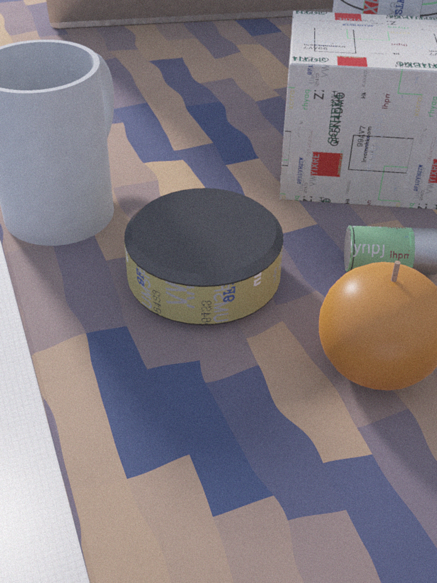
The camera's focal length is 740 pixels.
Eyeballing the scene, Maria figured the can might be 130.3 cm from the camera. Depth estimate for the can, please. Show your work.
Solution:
True size: about 8.1 cm
Edge pixels: (126, 256), (281, 256)
Size in pixels = 281 - 126 = 155 px
Depth = focal length * true size / size in pixels = 740 * 8.1 / 155 = 38.7 cm
